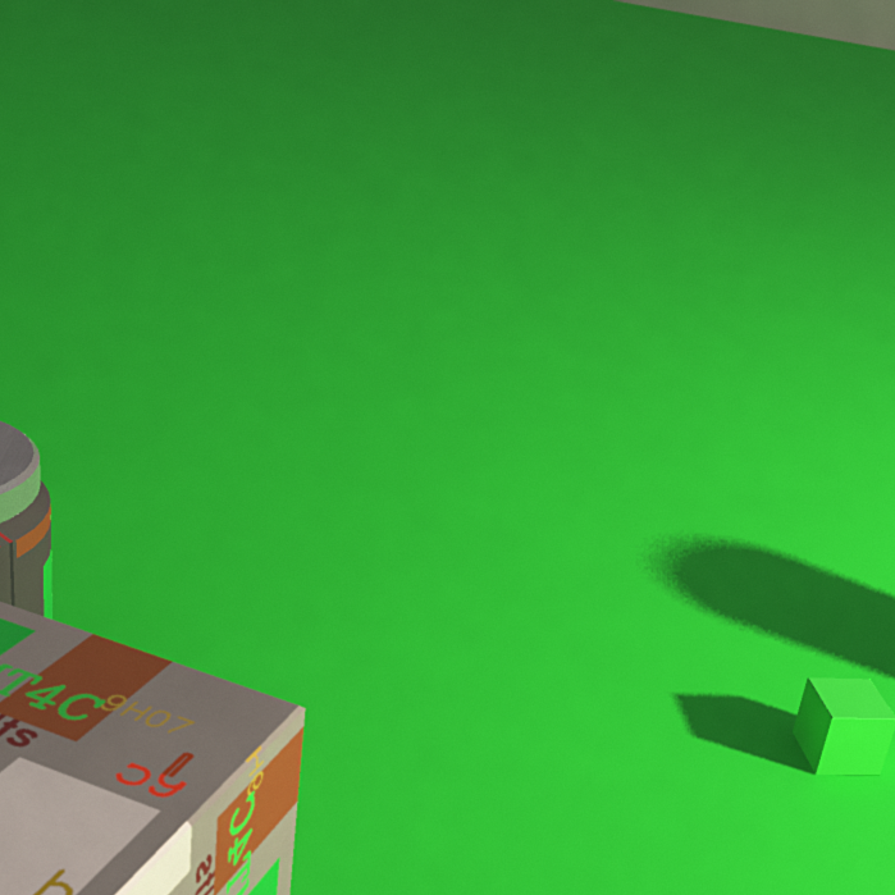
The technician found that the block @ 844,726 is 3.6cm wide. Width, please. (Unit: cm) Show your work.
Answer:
Actual span ~ 3.6 cm (your figure)
Answer: 3.6 cm
